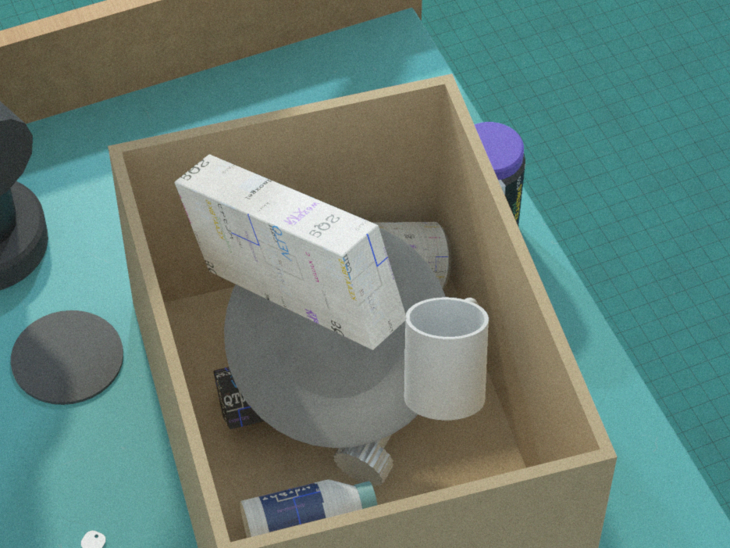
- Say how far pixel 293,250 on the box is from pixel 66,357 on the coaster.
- 0.35 meters.
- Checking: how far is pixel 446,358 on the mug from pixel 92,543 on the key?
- 0.35 meters.
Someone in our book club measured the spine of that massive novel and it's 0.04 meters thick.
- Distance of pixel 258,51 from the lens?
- 1.94 meters.
